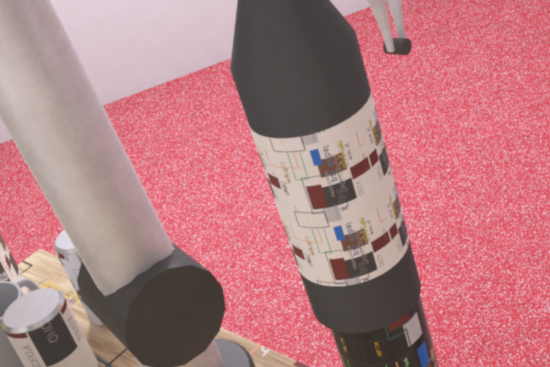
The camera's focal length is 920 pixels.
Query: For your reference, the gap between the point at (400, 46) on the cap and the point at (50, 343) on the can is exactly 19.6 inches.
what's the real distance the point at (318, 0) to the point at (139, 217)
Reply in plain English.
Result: The 3D distance between the point at (318, 0) and the point at (139, 217) comes to 14.8 inches.
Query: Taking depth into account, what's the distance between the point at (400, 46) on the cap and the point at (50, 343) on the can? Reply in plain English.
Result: The 3D distance between the point at (400, 46) on the cap and the point at (50, 343) on the can comes to 19.6 inches.
